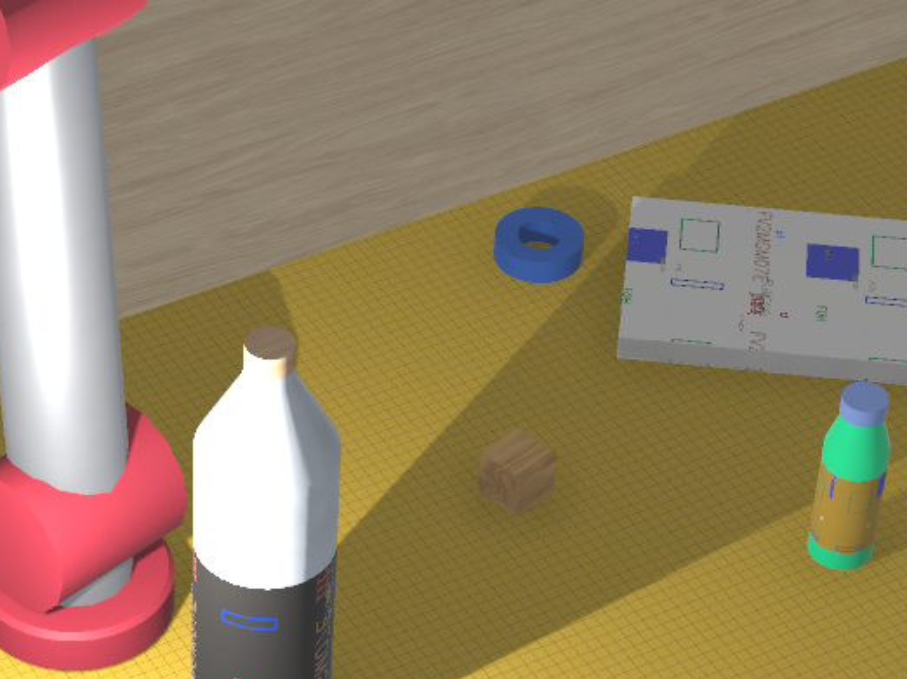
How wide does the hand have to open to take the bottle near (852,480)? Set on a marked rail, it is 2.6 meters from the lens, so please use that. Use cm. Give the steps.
Depth = 260.0 cm, as given
Edge pixels: (819, 470), (884, 481)
Span in the image = √((884 − 819)² + (481 − 470)²) = 66 px
Focal length ≈ 3810 px
Physical span = depth × span in the image ÷ focal length = 260.0 × 66 ÷ 3810 = 4.5 cm
